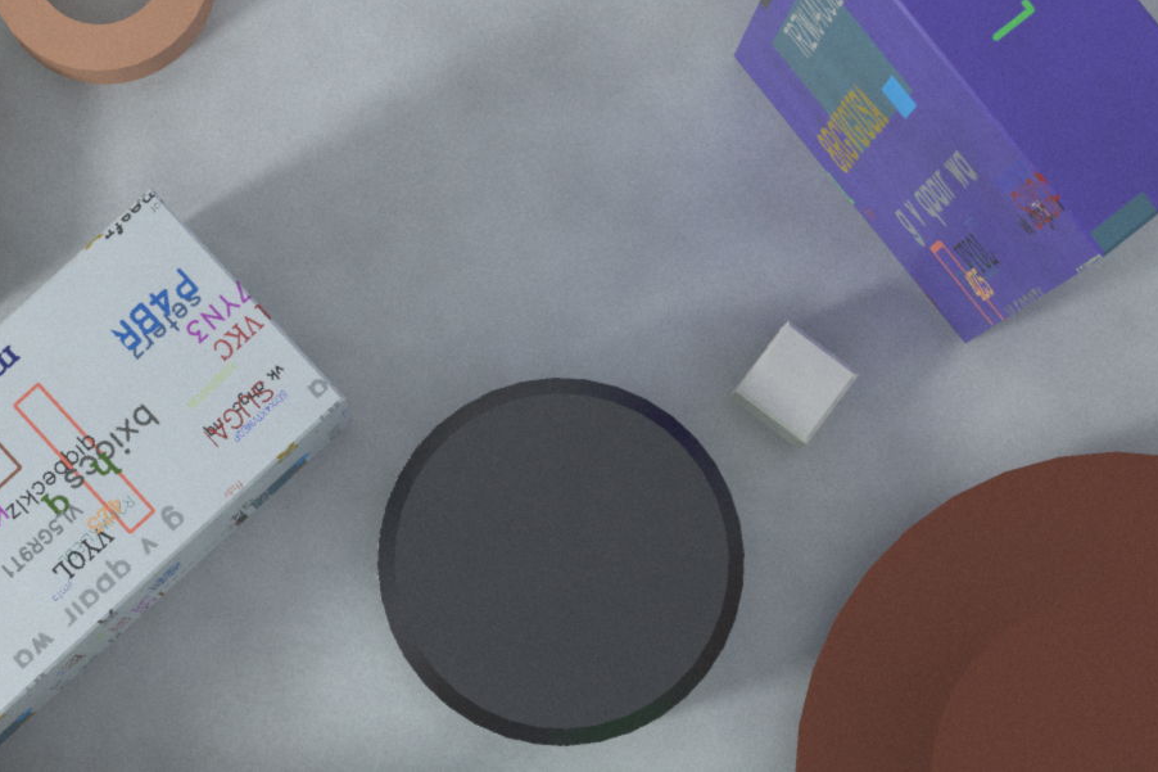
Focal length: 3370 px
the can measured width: 8 cm.
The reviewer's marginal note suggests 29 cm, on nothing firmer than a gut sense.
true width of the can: 8 cm.
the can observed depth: 78 cm.
